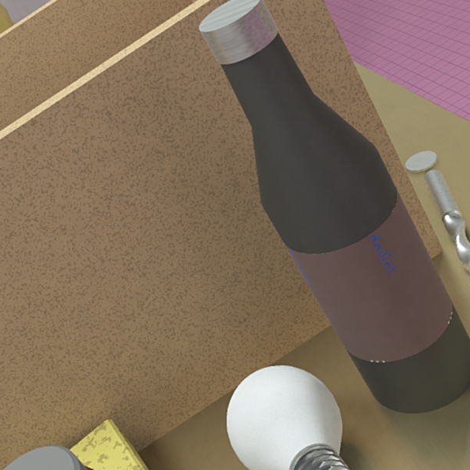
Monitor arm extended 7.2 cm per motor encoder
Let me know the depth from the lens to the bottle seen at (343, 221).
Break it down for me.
Real span ≈ 5.8 cm
Edges: (280, 236), (389, 173)
Span in pixels = √((389 - 280)² + (236 - 173)²) = 126 px
Focal length ≈ 790 px
Distance = focal length · real span / span in pixels = 790 · 5.8 / 126 = 36.4 cm
